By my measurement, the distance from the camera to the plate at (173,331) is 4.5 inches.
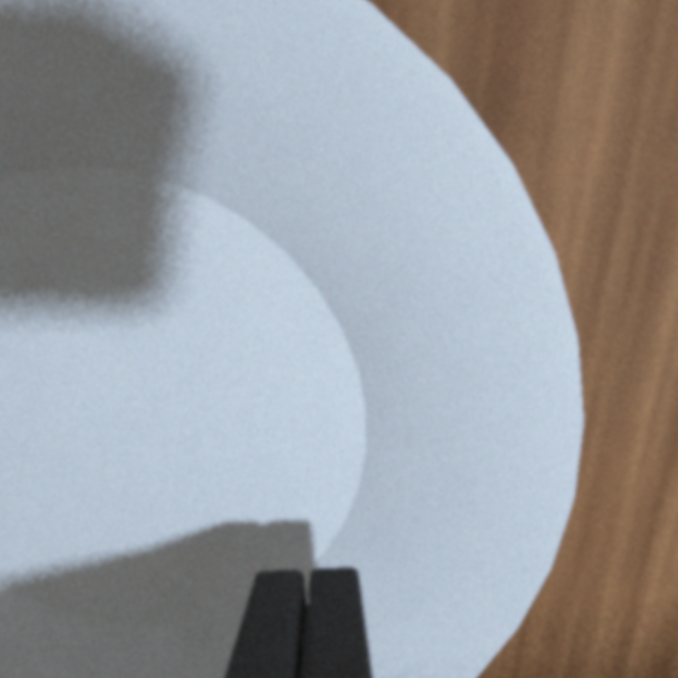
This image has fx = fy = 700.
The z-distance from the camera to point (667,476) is 4.7 inches.
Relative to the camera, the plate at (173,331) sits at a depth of 4.5 inches.
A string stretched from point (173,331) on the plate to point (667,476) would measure 3.5 inches.
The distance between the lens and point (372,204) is 3.9 inches.
